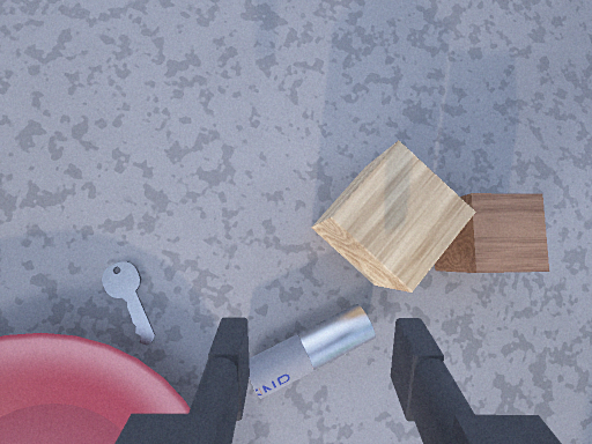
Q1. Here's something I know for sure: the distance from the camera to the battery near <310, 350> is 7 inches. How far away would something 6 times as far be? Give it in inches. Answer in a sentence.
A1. That comes to 42 inches.

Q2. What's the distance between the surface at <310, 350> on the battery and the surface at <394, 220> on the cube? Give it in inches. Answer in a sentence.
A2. It comes to 3 inches.

